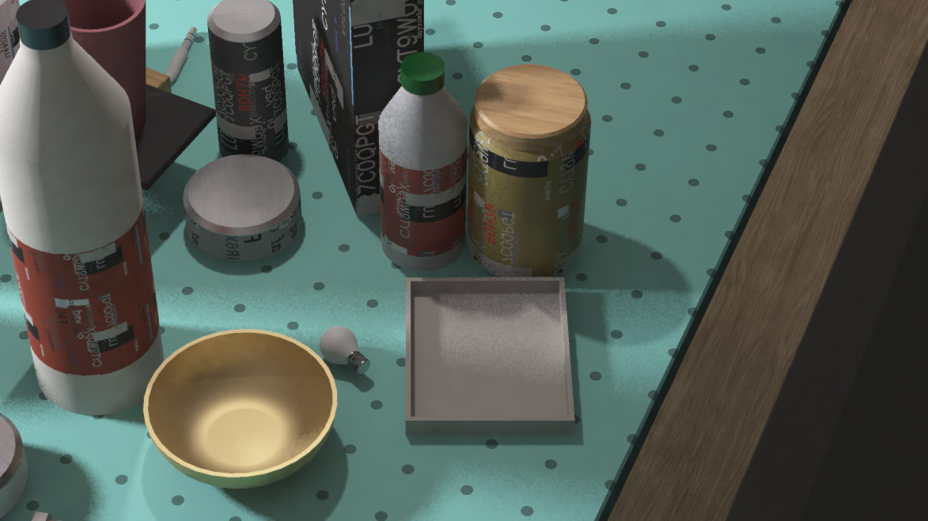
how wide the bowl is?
0.13 meters
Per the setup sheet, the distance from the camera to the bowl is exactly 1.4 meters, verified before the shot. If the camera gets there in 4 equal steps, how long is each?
0.35 meters
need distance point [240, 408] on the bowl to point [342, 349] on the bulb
0.08 meters
